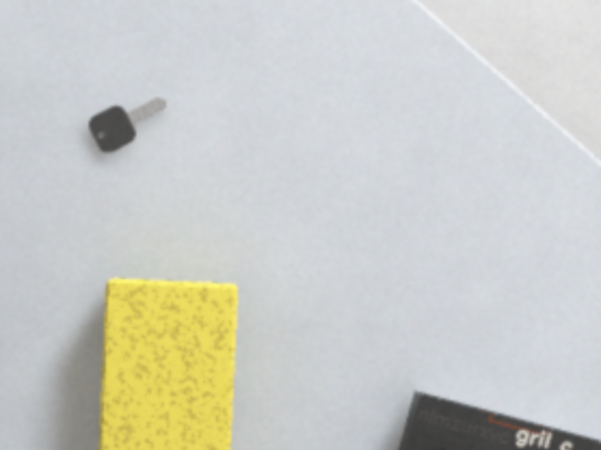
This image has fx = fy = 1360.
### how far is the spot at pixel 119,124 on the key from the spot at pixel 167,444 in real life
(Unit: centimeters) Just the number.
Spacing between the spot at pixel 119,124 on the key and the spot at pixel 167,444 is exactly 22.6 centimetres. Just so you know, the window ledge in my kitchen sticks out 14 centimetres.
22.6

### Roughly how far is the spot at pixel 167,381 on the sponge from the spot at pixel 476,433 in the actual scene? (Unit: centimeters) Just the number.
21.6

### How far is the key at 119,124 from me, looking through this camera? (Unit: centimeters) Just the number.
95.8

